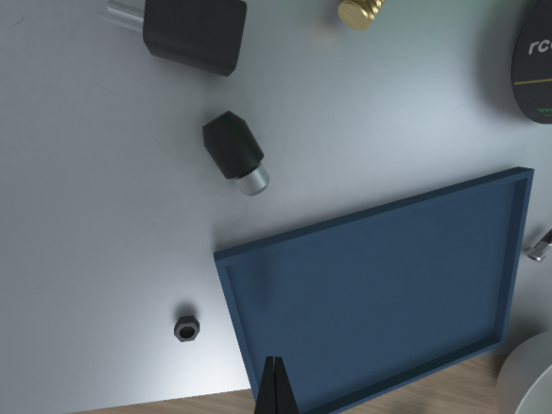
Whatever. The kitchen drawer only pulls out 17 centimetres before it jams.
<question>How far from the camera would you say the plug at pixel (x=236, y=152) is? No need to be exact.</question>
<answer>12 centimetres</answer>
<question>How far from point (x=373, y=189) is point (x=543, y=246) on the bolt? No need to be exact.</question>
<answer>16 centimetres</answer>
